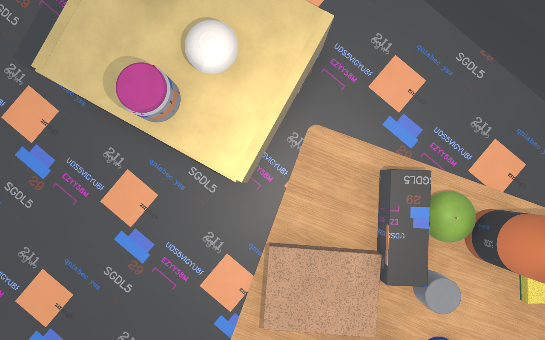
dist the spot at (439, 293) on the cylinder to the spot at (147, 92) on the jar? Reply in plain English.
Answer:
They're about 53.9 centimeters apart.
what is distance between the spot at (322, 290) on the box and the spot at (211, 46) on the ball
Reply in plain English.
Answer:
I get 42.9 centimeters.
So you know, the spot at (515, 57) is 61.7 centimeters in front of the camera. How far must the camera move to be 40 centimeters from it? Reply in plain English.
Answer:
That comes to 21.7 centimeters.
